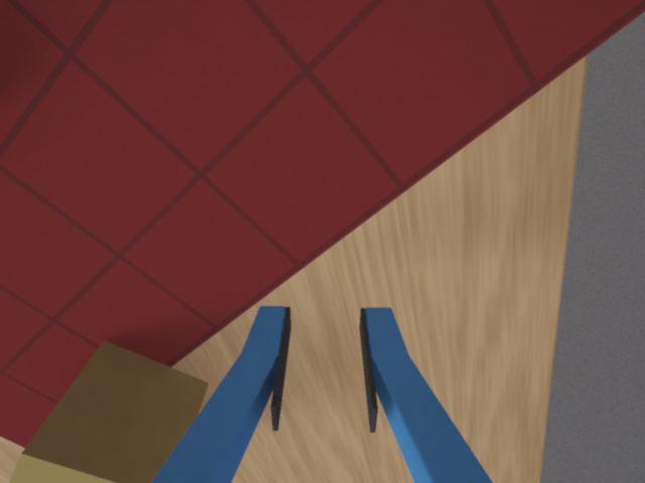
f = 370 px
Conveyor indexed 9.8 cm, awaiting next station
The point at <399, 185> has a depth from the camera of 13 cm.
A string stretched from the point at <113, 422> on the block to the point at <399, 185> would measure 14 cm.
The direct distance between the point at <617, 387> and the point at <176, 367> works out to 162 cm.
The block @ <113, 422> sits 14 cm from the camera.
